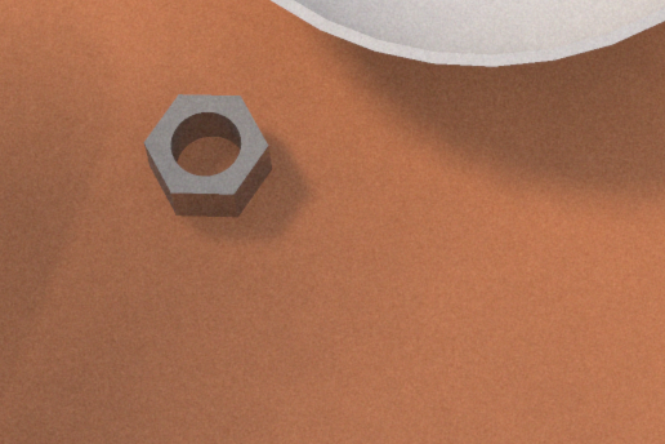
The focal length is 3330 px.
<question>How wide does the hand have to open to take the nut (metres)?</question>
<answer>about 0.029 metres</answer>
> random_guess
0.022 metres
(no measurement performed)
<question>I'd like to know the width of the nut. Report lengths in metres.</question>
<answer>about 0.029 metres</answer>
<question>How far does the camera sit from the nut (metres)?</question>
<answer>about 0.795 metres</answer>
